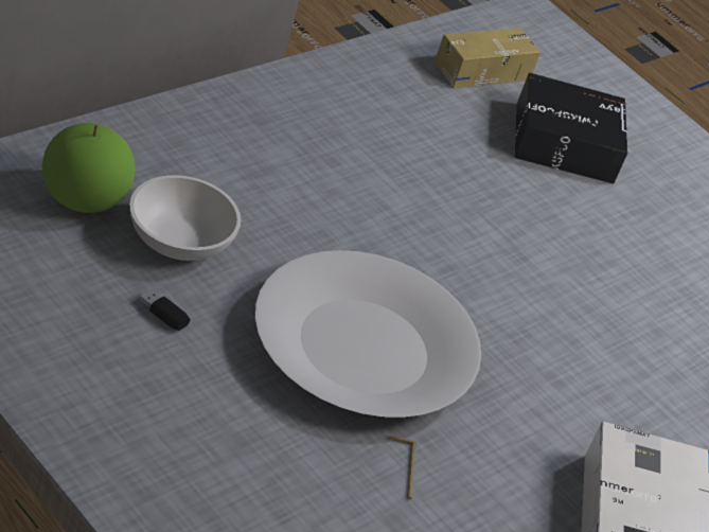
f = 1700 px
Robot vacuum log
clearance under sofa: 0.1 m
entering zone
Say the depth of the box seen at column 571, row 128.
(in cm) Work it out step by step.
True size ≈ 10.3 cm
Edge pixels: (516, 113), (627, 142)
Size in the image = √((627 - 516)² + (142 - 113)²) = 115 px
Depth = focal length × true size / size in the image = 1700 × 10.3 / 115 = 152.3 cm
